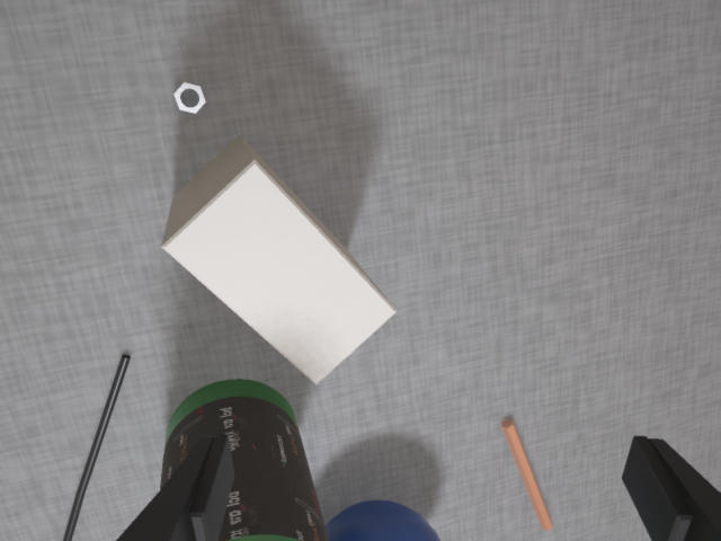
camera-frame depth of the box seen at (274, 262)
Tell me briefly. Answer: 166 millimeters, roughly.
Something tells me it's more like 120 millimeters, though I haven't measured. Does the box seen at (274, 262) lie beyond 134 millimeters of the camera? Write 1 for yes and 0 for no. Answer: 1
